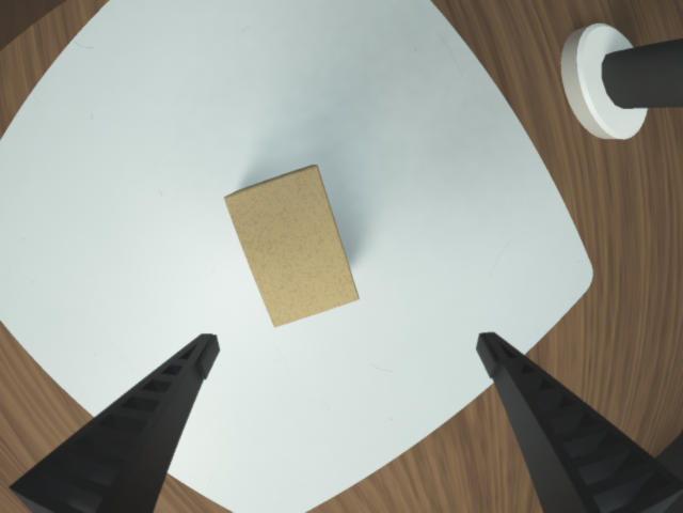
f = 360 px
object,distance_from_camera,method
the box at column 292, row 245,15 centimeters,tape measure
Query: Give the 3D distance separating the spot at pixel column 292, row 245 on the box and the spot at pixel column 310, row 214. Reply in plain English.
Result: It comes to 1.5 centimeters.
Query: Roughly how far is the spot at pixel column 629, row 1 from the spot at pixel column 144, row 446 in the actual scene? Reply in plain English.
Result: I get 39.8 centimeters.
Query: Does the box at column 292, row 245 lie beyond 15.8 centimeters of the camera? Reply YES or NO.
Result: NO
